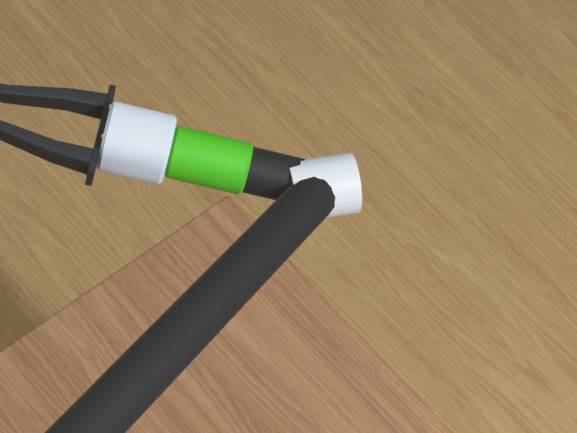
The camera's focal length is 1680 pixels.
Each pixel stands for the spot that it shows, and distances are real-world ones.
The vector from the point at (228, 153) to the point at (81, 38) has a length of 1.48 m.
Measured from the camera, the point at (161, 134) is 1.49 m away.
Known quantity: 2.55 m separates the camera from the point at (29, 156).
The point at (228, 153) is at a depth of 1.37 m.
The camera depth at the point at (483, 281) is 2.48 m.
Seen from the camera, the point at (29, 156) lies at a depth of 2.55 m.
